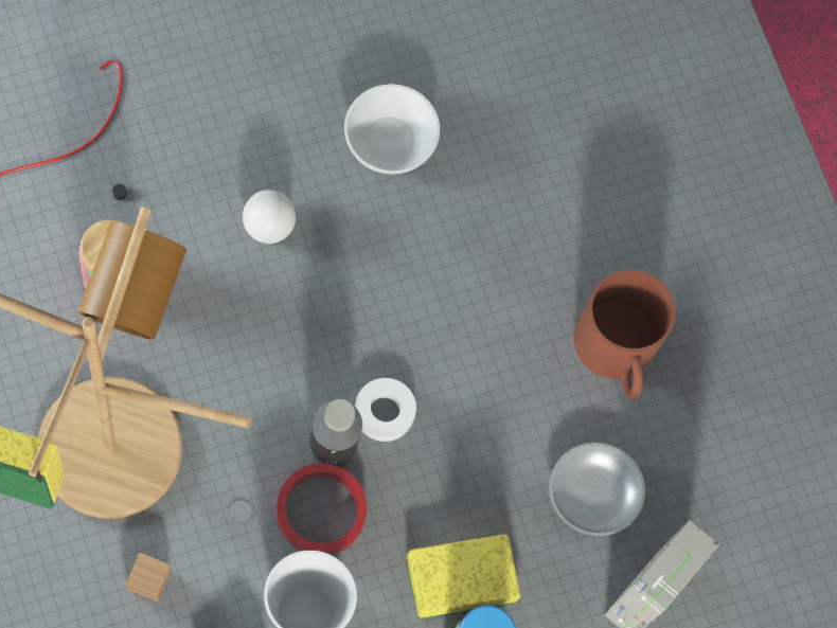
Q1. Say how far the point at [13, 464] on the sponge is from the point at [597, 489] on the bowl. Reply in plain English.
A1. 0.69 metres

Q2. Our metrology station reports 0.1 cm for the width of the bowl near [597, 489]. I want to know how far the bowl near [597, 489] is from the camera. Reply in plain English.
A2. It's roughly 2.28 metres from the lens.

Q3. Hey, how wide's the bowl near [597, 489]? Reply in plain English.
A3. That 0.1 cm doesn't fit this picture. I'd estimate 0.1 metres.

